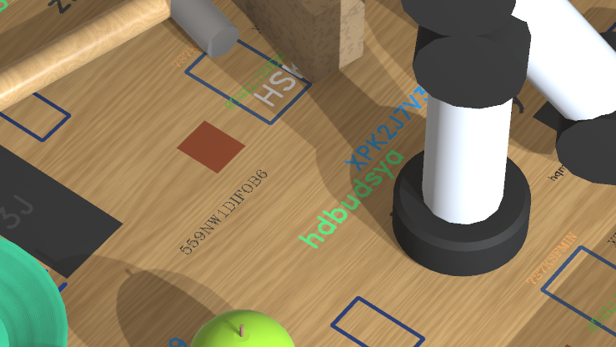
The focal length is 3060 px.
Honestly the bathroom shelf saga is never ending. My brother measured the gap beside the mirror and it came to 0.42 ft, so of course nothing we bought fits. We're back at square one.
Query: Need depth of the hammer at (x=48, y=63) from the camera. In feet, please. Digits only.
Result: 6.7
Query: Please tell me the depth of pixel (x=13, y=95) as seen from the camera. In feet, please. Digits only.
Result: 6.7
